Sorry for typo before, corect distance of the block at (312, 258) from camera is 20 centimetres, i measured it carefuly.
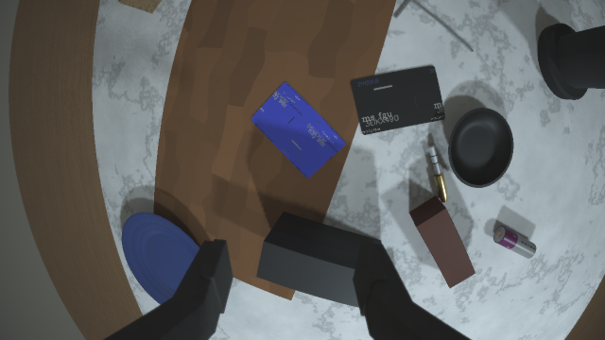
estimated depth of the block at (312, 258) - 20 centimetres
